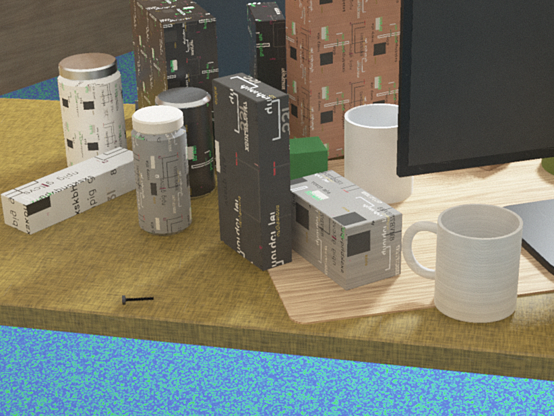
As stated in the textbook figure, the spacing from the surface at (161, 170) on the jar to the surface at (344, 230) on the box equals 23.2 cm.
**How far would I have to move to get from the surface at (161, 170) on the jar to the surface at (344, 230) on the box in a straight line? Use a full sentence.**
The straight-line distance between the surface at (161, 170) on the jar and the surface at (344, 230) on the box is 23.2 cm.

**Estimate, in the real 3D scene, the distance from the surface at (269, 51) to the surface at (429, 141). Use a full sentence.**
The straight-line distance between the surface at (269, 51) and the surface at (429, 141) is 38.2 cm.

